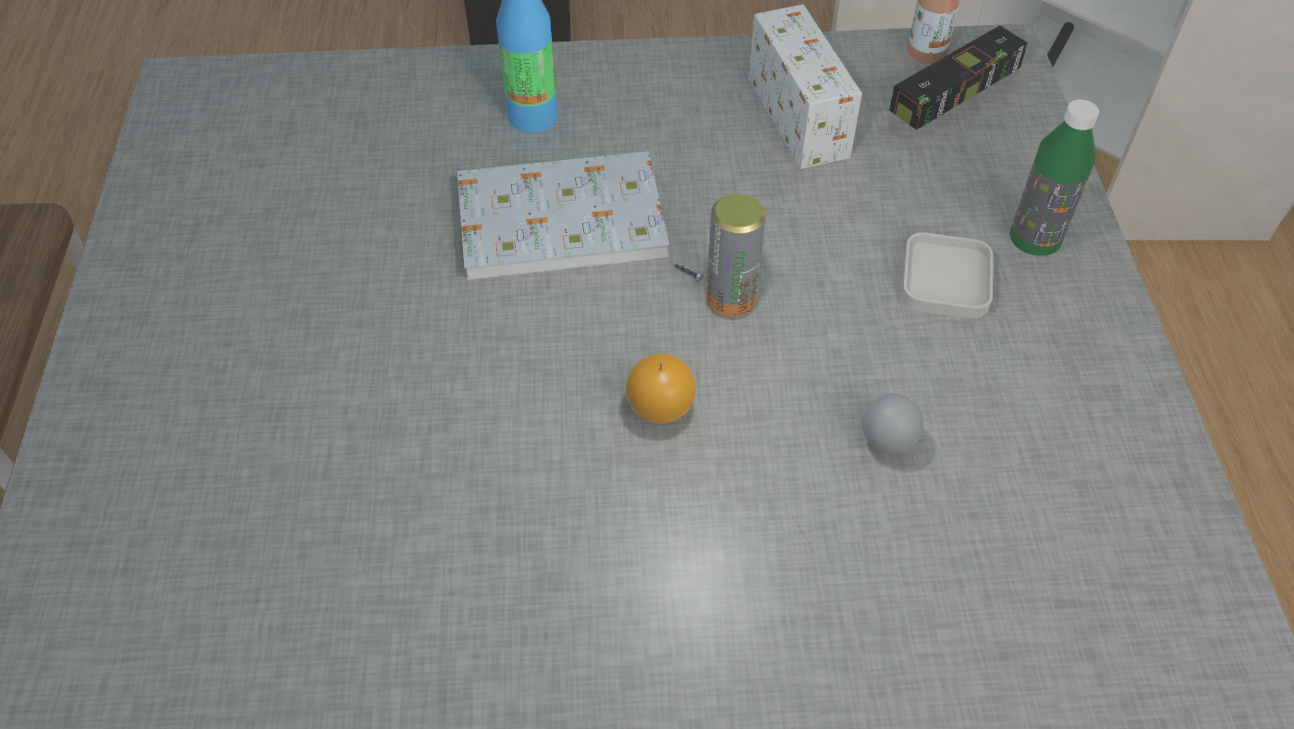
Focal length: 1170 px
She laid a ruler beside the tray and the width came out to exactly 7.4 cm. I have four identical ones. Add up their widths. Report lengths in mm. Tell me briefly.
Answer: That would be 296 millimeters.
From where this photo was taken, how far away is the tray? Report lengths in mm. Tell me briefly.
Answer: The z-distance from the camera to the tray is 982 millimeters.
